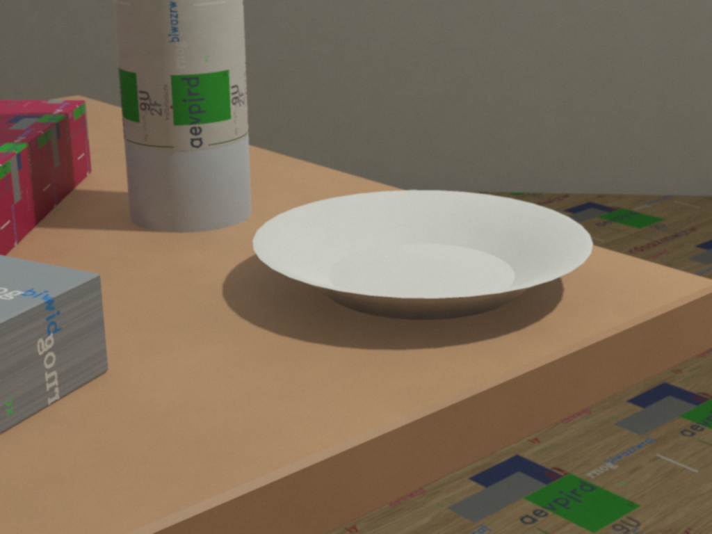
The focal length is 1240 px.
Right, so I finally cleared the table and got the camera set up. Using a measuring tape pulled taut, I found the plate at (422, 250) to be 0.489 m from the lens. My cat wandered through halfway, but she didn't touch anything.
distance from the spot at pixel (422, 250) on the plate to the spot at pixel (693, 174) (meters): 2.549
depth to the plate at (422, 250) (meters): 0.489
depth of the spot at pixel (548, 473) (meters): 1.691
